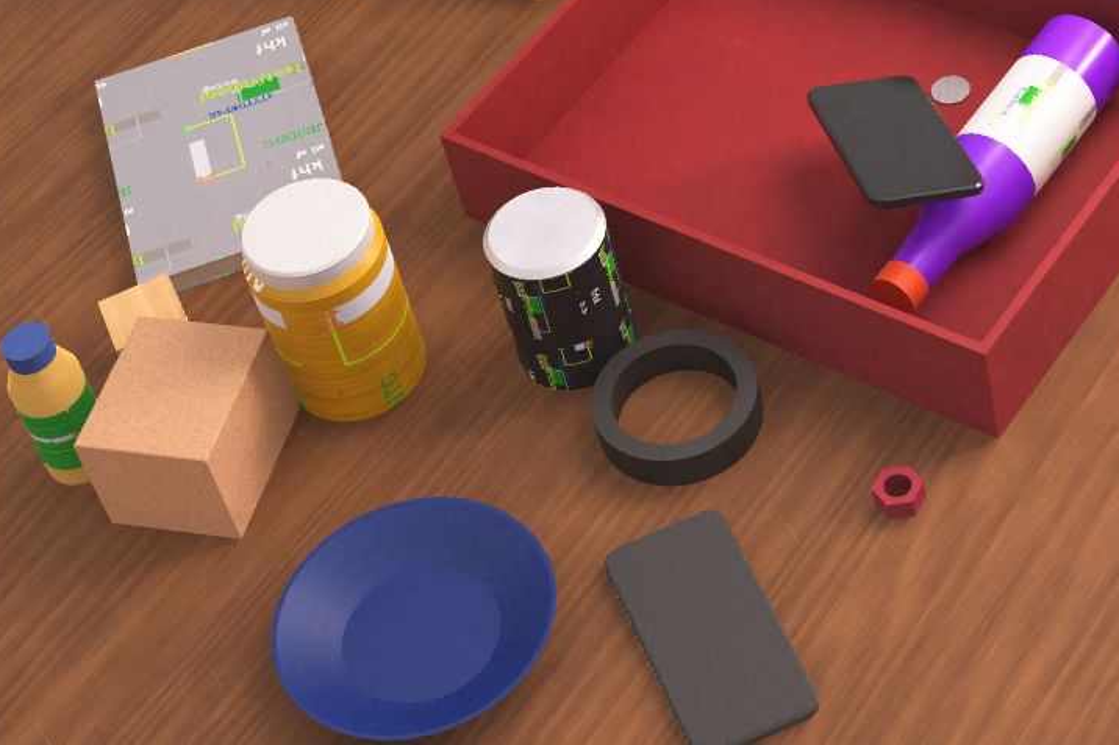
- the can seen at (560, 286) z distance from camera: 1.68 m
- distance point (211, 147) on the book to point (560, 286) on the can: 0.36 m
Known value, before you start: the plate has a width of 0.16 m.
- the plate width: 0.16 m
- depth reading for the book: 1.91 m
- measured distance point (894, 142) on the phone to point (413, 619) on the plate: 0.4 m
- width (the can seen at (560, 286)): 0.07 m
